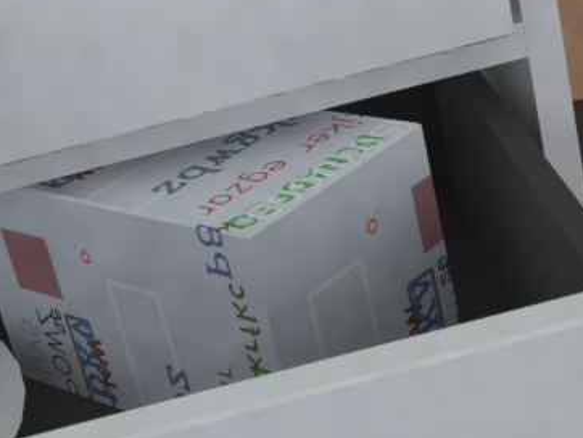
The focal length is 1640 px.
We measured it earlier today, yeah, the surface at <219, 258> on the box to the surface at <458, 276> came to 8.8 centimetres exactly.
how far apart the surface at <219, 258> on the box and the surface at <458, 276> 8.8 centimetres
